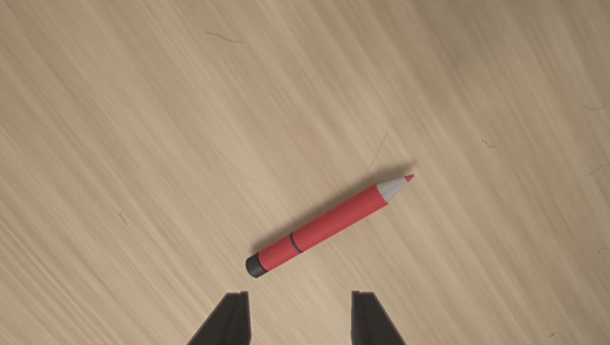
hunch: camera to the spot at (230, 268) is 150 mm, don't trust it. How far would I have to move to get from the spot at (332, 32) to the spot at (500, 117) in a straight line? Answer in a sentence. The direct distance between the spot at (332, 32) and the spot at (500, 117) works out to 75 mm.
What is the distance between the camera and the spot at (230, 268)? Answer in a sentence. In camera coordinates, the spot at (230, 268) has a depth of 172 mm.
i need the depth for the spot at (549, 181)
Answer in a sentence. The distance from the camera to the spot at (549, 181) is 141 mm.
